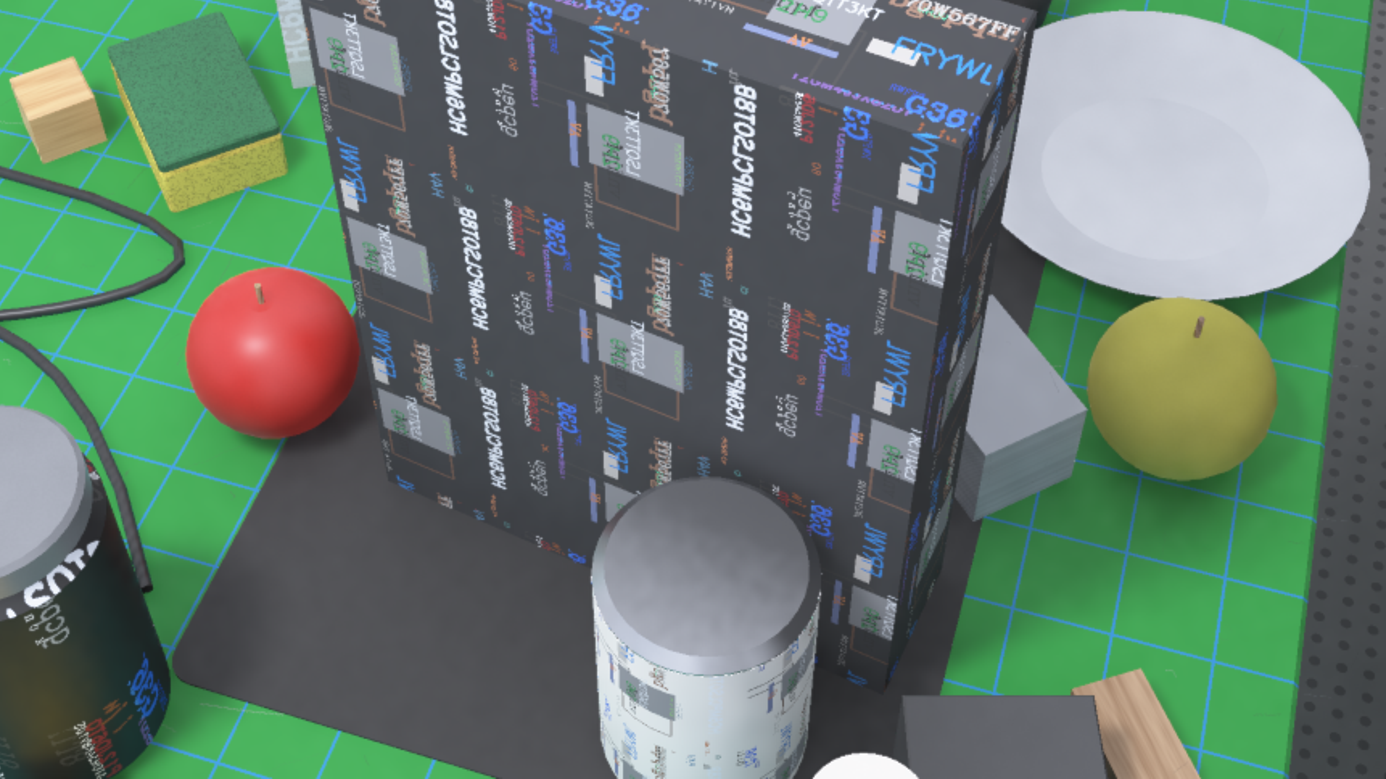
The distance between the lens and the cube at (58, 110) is 0.92 meters.
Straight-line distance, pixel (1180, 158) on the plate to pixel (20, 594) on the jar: 0.54 meters.
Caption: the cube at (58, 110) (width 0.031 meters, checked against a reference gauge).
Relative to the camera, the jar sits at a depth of 0.615 meters.
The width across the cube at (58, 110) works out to 0.031 meters.
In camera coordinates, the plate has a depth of 0.885 meters.
